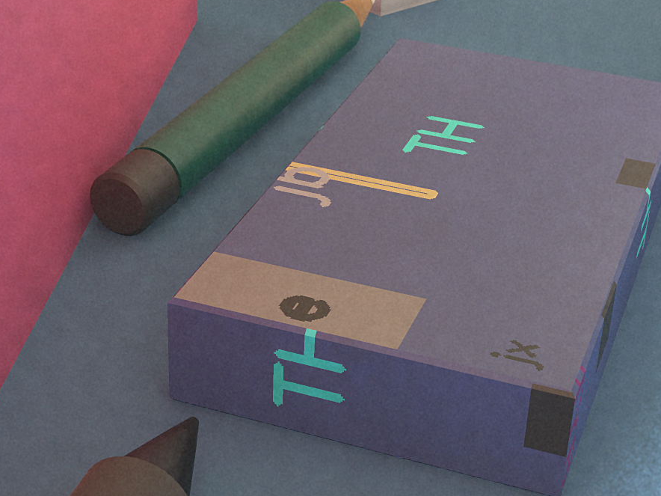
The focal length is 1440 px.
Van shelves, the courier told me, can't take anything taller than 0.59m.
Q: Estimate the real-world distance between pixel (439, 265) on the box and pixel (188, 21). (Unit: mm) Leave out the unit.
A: 161
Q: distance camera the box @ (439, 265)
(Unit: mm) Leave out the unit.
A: 245
